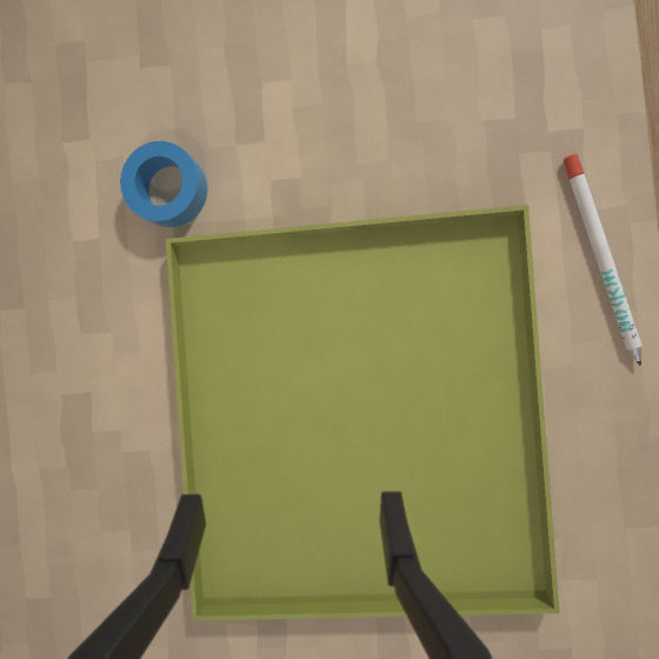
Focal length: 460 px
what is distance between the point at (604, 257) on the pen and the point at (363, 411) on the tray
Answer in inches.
~7 inches
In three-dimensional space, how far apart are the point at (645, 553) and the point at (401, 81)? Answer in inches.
~13.3 inches
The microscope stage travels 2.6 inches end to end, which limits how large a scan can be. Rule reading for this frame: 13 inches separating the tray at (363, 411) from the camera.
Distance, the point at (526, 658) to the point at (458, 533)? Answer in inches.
~3.9 inches
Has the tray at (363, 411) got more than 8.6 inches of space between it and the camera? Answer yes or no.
yes
